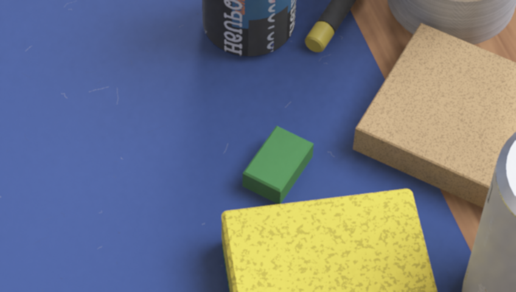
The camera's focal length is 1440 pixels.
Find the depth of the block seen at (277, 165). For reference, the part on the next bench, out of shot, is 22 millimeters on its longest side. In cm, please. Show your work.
Real size ≈ 3.8 cm
Edges: (258, 193), (297, 135)
Size in pixels = √((297 - 258)² + (193 - 135)²) = 70 px
Depth = focal length · real size / size in pixels = 1440 · 3.8 / 70 = 78.2 cm
